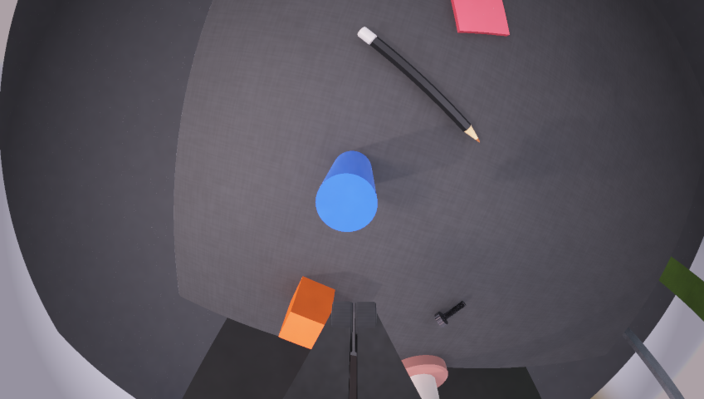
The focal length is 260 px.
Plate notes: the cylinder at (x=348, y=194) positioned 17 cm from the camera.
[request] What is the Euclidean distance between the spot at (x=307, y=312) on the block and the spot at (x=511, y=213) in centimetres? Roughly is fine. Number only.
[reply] 28
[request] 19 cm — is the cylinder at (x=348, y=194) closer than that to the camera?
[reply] yes
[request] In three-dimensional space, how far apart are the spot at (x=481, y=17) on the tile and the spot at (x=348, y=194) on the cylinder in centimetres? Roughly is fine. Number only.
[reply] 24
